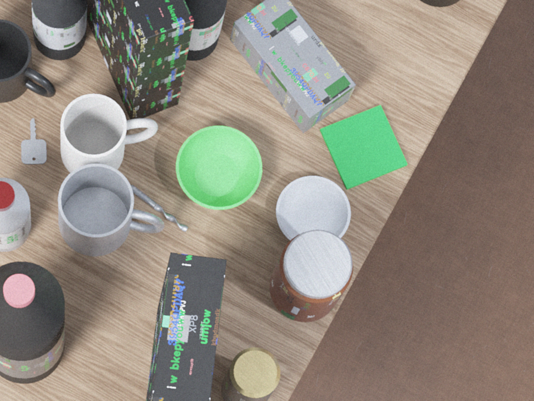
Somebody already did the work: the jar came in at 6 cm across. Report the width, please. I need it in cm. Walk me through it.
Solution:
True size = 6.0 cm, as given
So the width is 6.0 cm.
